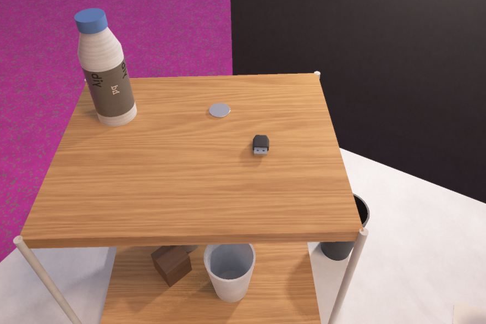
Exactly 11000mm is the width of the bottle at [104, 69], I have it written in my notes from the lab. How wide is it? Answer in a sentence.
I think there's been a mix-up: it looks like 45mm, not 11000mm.

